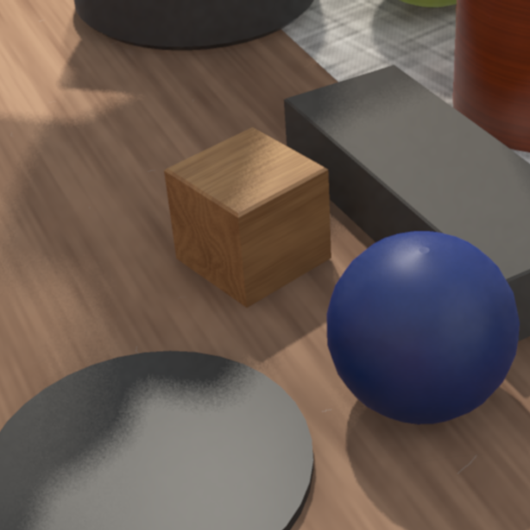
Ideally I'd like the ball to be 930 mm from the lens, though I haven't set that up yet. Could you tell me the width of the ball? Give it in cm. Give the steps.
Depth ≈ 33.1 cm
Endpoints: (326, 328), (519, 328)
Apparent size = 519 - 326 = 193 px
Focal length ≈ 1160 px
Real size = depth · apparent size / focal length = 33.1 · 193 / 1160 = 5.5 cm
